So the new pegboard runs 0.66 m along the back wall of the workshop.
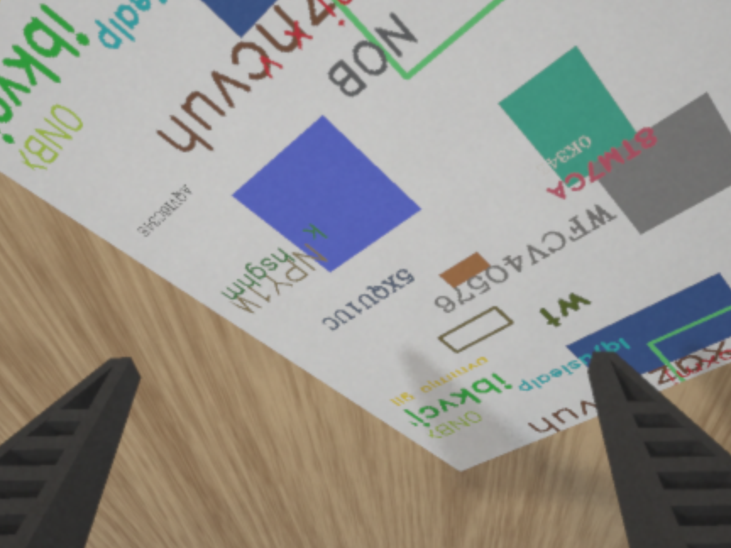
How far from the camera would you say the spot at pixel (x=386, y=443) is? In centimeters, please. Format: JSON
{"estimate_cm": 28.1}

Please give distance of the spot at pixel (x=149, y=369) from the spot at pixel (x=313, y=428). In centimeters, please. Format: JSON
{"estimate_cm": 7.6}

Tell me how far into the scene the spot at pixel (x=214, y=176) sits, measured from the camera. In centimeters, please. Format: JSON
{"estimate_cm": 18.7}

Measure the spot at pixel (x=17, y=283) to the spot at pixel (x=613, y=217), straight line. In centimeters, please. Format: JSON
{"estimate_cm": 20.9}

